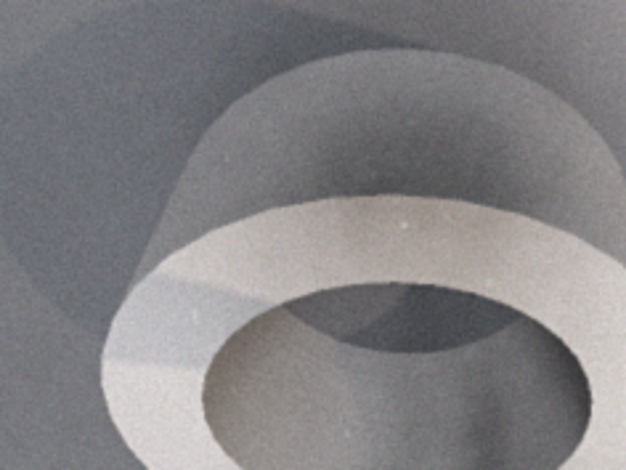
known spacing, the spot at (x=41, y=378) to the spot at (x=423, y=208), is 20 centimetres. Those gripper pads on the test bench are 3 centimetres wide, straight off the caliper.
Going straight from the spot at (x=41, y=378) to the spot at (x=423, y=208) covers 20 centimetres.
